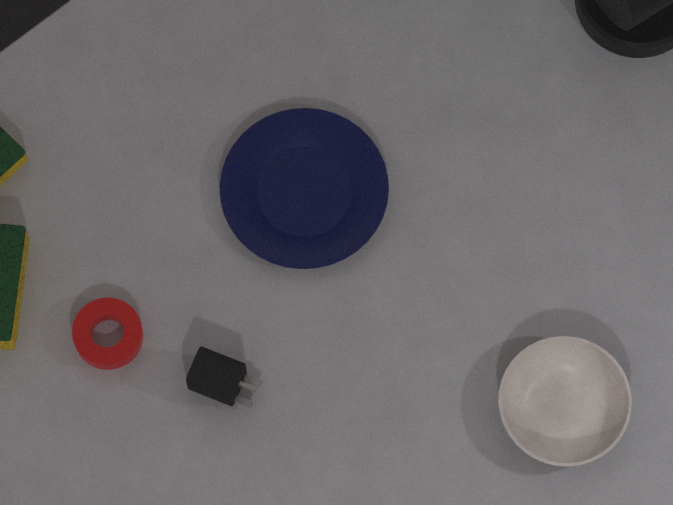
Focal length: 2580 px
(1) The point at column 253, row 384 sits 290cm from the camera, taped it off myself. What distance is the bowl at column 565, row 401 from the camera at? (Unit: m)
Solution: 2.9 metres.
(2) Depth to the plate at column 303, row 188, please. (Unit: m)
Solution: 2.98 metres.
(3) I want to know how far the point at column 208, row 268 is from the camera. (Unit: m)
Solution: 2.95 metres.
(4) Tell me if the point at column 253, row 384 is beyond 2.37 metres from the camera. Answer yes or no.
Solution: Yes.
